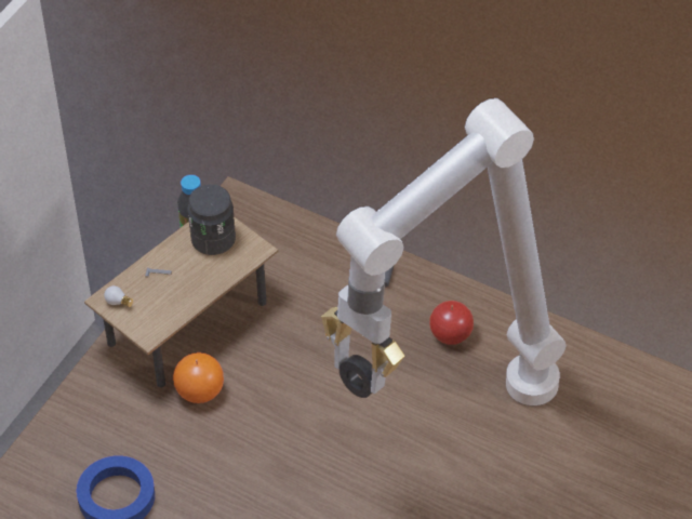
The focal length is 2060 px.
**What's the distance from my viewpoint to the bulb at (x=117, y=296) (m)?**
Maybe 3.12 m.

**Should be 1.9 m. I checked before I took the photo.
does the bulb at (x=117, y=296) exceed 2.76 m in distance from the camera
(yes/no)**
No.

